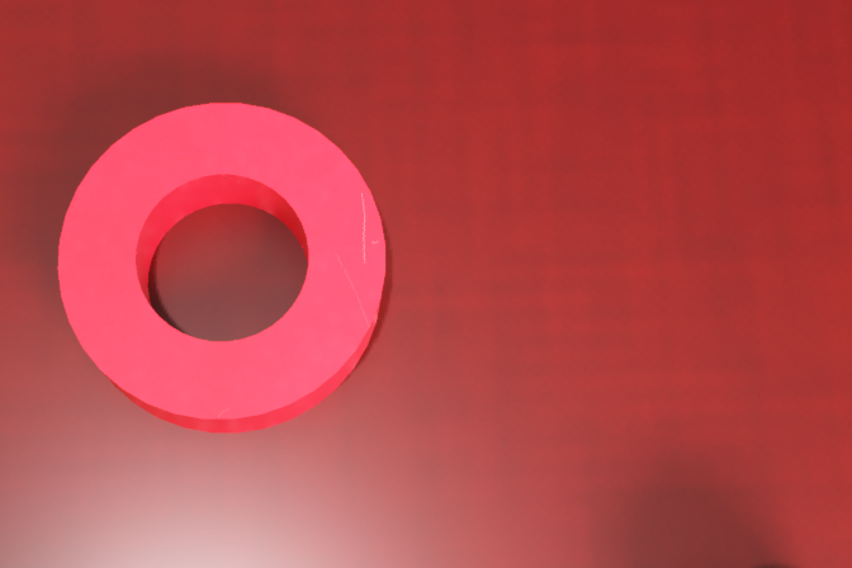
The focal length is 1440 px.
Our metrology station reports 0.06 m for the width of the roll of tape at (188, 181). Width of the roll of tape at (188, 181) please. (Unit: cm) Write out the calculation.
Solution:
Actual size ≈ 6.0 cm (as stated)
Answer: 6.0 cm
